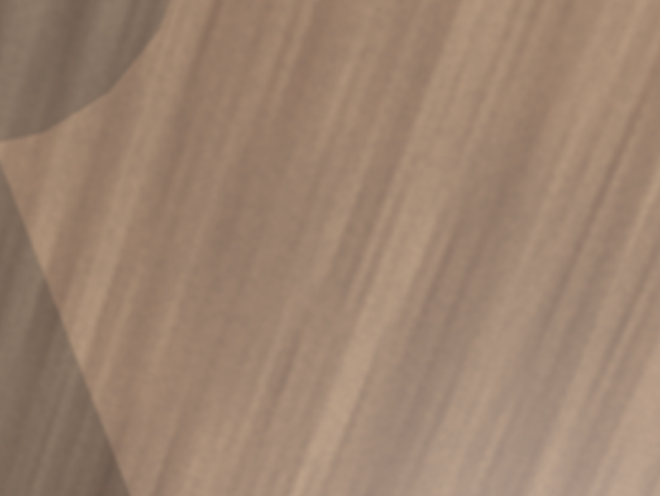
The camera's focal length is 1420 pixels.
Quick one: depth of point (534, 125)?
10.5 centimeters
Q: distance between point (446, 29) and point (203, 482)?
3.9 centimeters
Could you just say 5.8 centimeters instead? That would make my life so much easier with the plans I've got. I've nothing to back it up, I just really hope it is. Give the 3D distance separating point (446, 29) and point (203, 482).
3.9 centimeters
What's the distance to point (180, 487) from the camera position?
11 centimeters
